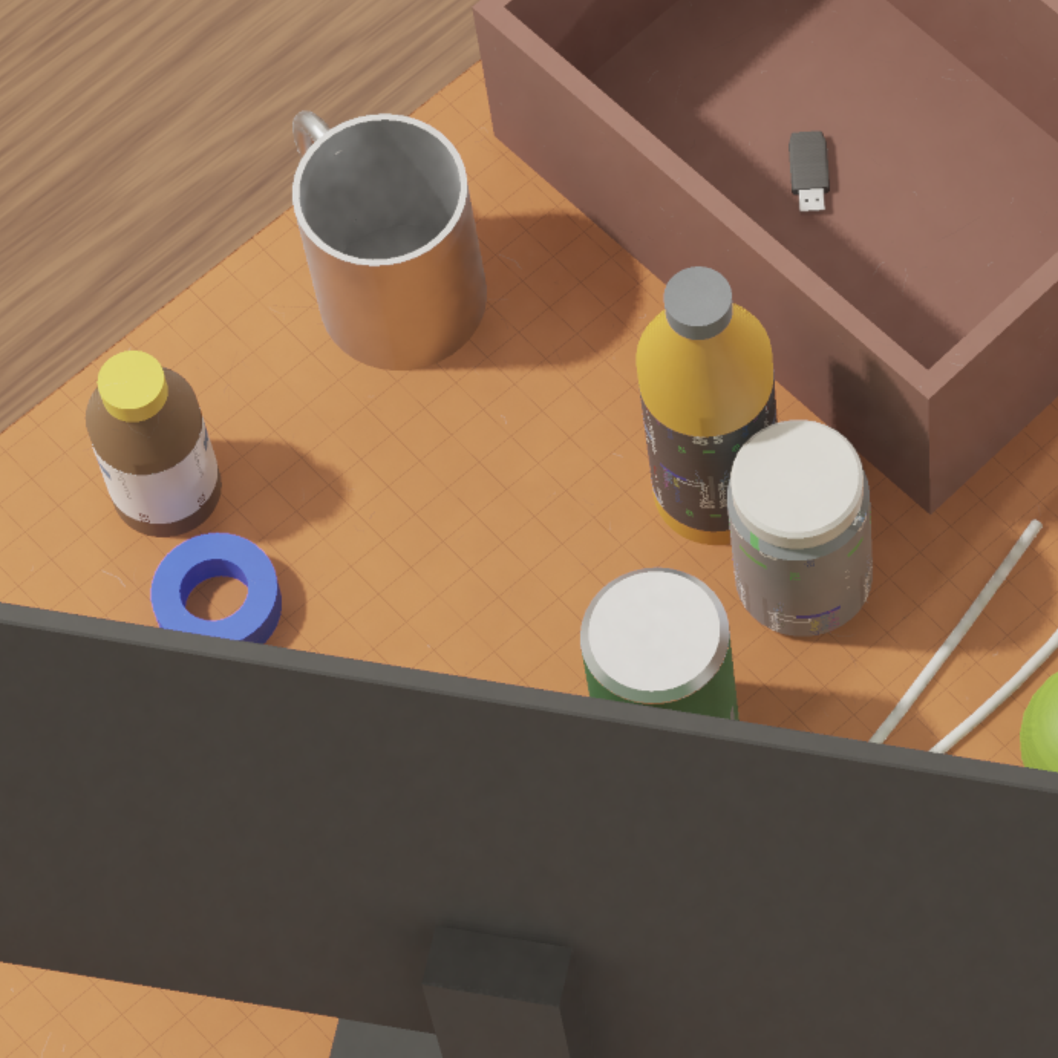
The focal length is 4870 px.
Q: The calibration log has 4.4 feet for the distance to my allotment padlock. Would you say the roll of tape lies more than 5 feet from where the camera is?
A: yes
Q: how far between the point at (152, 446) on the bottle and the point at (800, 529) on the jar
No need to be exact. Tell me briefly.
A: Roughly 1 foot in a straight line.
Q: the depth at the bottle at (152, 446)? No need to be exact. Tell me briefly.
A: Estimated at 7 feet.
